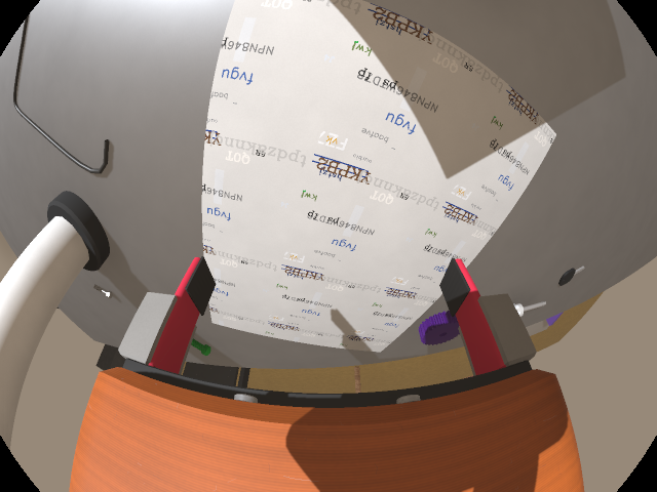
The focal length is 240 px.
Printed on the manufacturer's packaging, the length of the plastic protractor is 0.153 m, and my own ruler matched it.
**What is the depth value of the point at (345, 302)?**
About 0.205 m from the camera.

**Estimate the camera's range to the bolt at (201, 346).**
It's about 0.268 m away.

